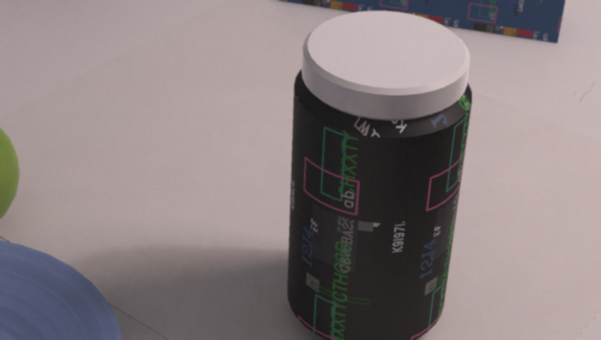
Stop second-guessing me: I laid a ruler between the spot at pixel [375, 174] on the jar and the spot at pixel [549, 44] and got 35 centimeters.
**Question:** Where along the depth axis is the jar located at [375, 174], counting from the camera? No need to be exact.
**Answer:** Roughly 47 centimeters.

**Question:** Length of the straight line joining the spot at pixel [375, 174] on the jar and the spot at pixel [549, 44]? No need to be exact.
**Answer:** 35 centimeters.

